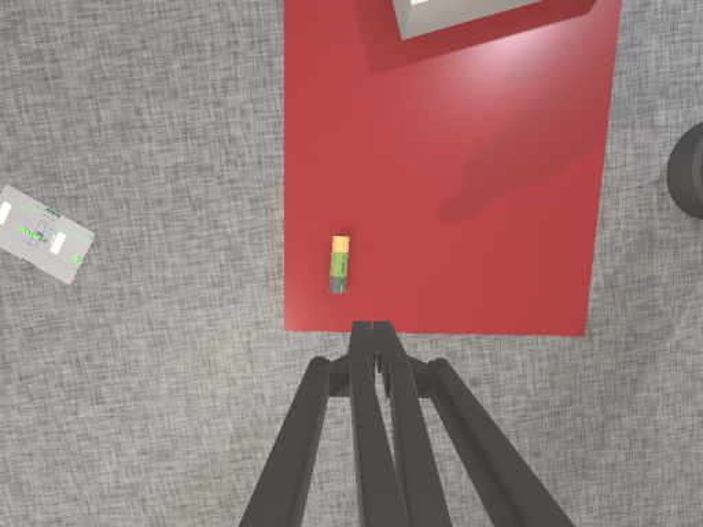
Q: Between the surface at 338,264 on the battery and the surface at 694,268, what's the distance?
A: roughly 332 mm
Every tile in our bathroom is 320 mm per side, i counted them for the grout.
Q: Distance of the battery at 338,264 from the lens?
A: roughly 232 mm
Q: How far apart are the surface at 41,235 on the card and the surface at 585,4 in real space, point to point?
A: roughly 510 mm
